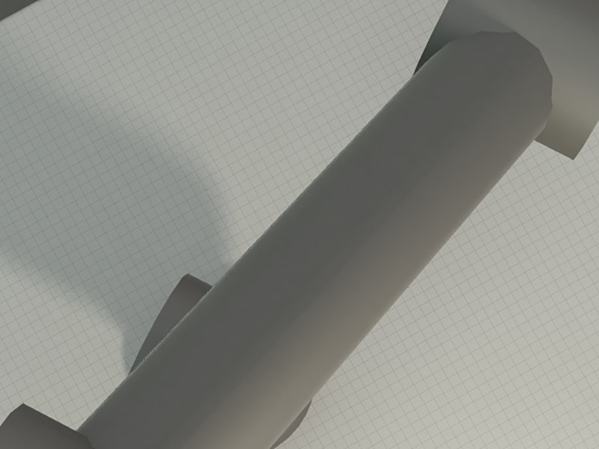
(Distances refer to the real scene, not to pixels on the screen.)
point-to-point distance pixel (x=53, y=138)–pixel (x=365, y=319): 0.55 m.
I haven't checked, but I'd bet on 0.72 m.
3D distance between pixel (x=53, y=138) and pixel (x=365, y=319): 0.55 m.
